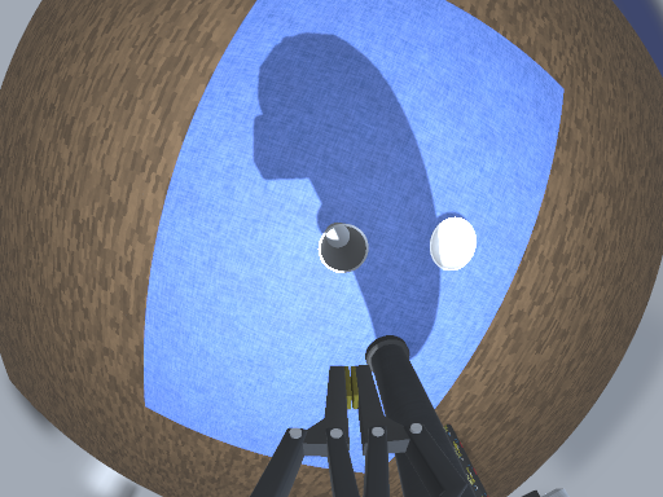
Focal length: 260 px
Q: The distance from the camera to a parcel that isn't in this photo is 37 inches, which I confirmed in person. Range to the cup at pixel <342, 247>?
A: ~17.6 inches
